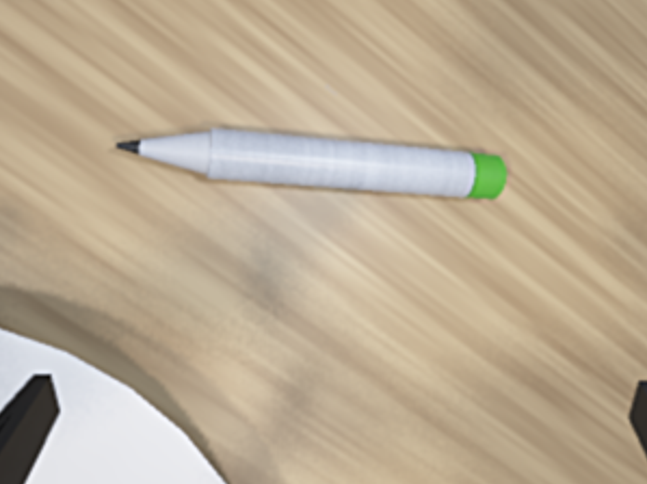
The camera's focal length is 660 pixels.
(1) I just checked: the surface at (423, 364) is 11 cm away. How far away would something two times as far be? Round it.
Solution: 22 cm
